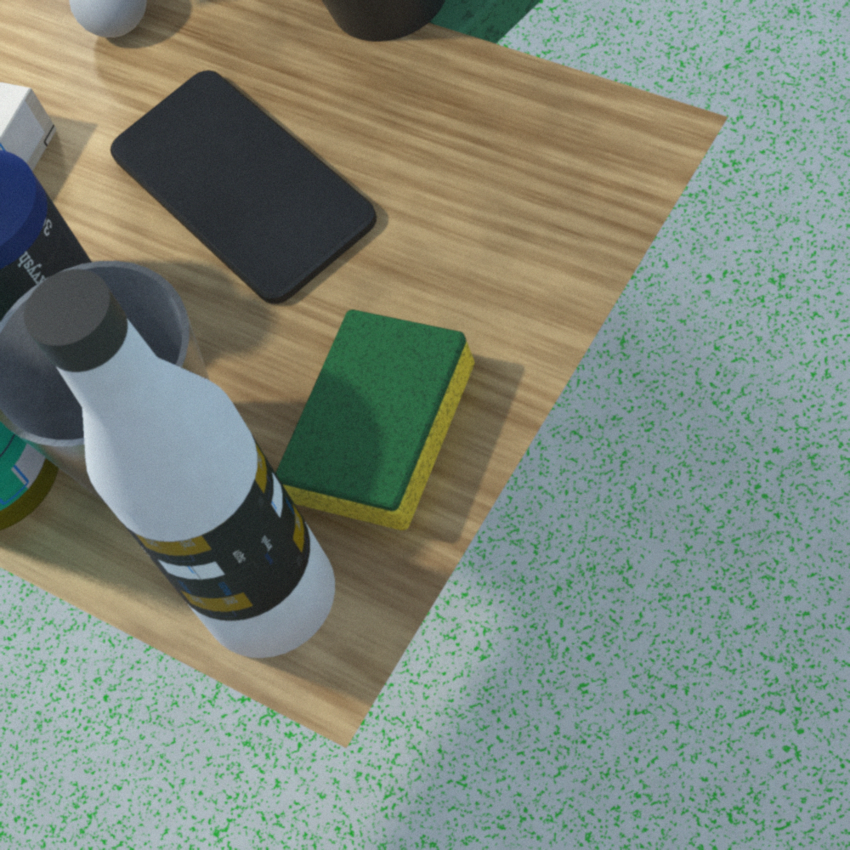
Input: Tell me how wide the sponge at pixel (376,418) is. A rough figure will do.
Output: ~6 cm
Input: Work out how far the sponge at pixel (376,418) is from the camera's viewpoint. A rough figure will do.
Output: ~80 cm
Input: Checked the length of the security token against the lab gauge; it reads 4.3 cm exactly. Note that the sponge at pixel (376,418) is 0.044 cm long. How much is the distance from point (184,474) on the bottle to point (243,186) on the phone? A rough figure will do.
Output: ~28 cm
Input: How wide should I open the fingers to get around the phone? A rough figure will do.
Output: ~7 cm
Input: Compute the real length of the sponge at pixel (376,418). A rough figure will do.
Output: 0.044 cm can't be right. It looks like about 9 cm.
